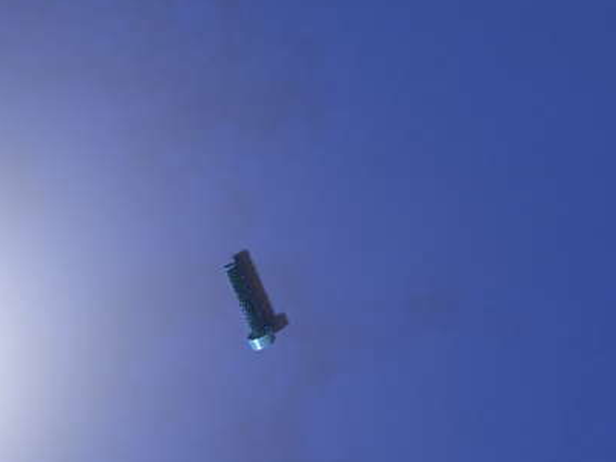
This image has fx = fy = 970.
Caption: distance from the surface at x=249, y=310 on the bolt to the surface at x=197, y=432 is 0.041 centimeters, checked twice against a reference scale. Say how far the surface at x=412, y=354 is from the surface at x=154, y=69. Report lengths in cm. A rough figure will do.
roughly 8 centimeters
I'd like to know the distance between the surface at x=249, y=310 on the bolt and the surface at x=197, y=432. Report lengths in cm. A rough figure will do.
0.041 centimeters can't be right. It looks like about 3 centimeters.
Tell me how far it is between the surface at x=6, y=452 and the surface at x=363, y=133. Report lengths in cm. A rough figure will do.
roughly 11 centimeters
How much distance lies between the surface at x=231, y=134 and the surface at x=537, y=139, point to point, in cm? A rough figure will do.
roughly 6 centimeters
